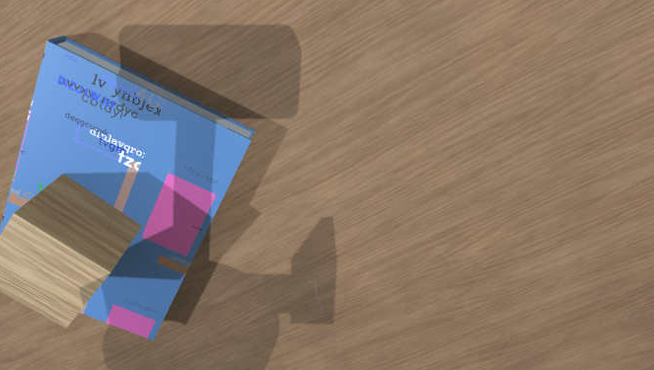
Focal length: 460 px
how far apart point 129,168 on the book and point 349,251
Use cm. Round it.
15 centimetres
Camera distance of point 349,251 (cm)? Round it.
31 centimetres
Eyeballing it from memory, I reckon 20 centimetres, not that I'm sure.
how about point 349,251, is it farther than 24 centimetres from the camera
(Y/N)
Y
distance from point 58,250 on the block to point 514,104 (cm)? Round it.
26 centimetres
